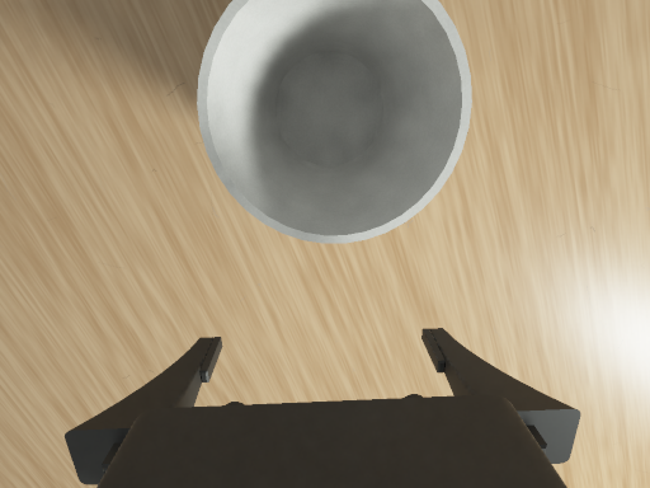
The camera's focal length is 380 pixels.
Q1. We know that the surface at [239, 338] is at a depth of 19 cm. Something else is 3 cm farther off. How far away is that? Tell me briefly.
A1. Going by the figure you gave, it's 22 cm.

